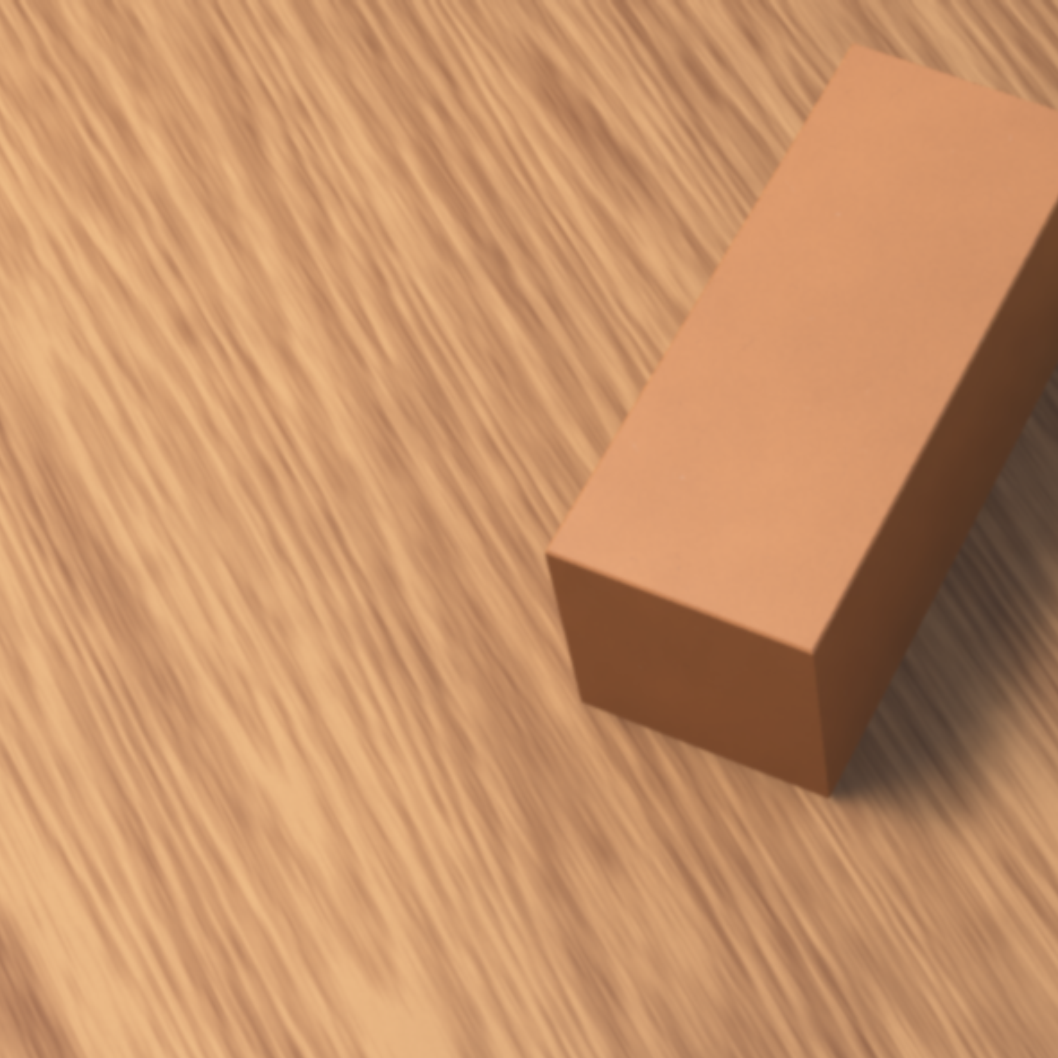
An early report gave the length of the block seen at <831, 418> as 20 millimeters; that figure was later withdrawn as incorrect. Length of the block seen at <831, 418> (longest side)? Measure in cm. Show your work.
Distance from the camera ≈ 48.6 cm
Edge pixels: (658, 730), (994, 90)
Size in the image = √((994 − 658)² + (730 − 90)²) = 723 px
Focal length ≈ 3050 px
True size = distance from the camera × size in the image / focal length = 48.6 × 723 / 3050 = 11.5 cm
